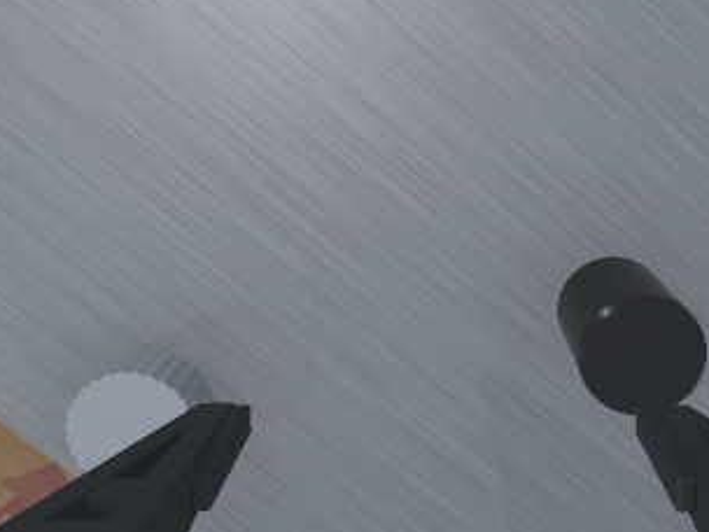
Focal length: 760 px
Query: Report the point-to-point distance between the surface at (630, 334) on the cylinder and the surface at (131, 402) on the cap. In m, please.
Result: 0.143 m
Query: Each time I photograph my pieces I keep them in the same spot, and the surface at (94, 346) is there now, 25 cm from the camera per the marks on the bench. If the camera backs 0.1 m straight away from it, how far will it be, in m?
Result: 0.35 m
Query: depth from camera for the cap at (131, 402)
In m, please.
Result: 0.234 m
